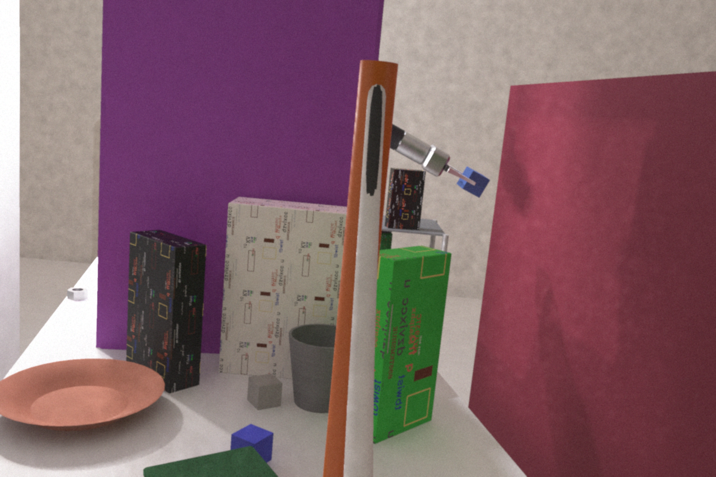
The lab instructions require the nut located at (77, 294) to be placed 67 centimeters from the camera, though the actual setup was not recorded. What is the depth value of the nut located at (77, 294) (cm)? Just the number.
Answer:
97.7
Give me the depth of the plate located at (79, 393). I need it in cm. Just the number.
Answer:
66.7
